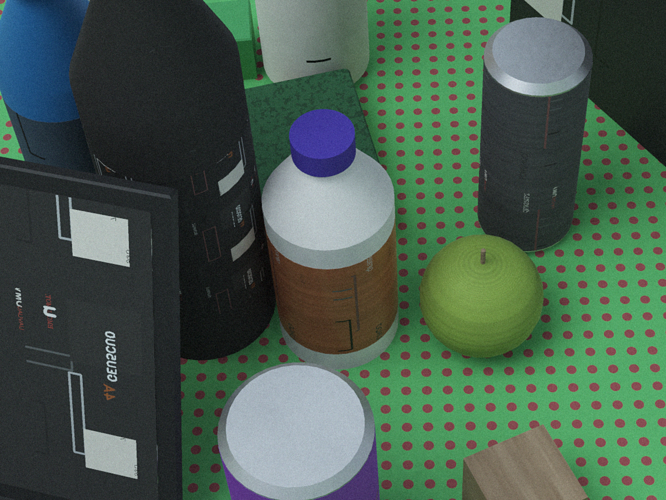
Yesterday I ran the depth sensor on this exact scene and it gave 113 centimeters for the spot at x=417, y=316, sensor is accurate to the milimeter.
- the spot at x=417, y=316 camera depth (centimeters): 113
